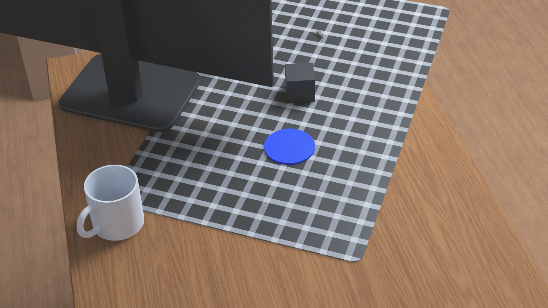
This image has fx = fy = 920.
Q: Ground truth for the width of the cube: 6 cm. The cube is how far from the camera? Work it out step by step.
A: Real size = 6.0 cm (your figure)
Edges: (285, 83), (314, 82)
Apparent size = √((314 − 285)² + (83 − 82)²) = 29 px
Depth = focal length × real size ÷ apparent size = 920 × 6.0 ÷ 29 = 190.3 cm
